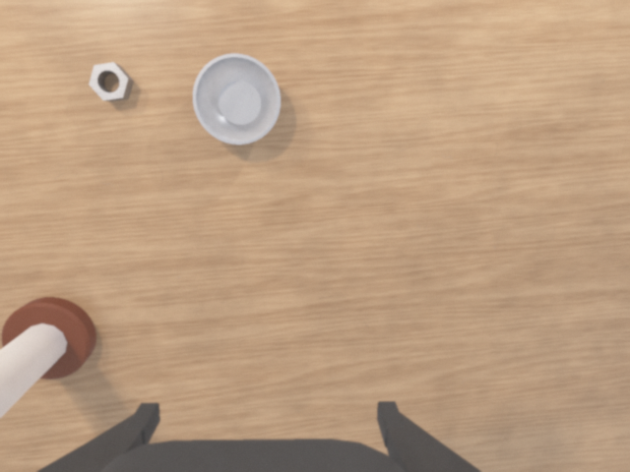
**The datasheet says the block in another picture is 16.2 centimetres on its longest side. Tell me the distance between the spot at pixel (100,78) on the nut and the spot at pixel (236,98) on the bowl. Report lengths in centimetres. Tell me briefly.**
That's roughly 12.9 cm.

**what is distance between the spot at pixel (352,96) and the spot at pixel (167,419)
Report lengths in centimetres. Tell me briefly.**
Just about 43 cm.

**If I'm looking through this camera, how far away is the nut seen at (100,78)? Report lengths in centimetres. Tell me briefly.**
About 40 cm from the camera.

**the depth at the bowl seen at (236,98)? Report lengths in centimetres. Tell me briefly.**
Close to 42 cm.

